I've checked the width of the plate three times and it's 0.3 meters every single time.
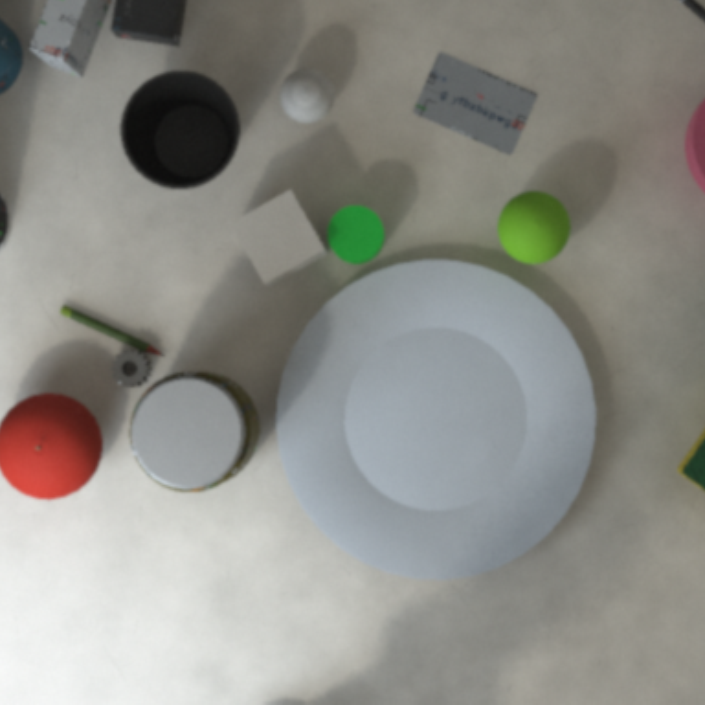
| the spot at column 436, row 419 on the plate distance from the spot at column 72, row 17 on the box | 0.5 meters |
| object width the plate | 0.3 meters |
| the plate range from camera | 1.96 meters |
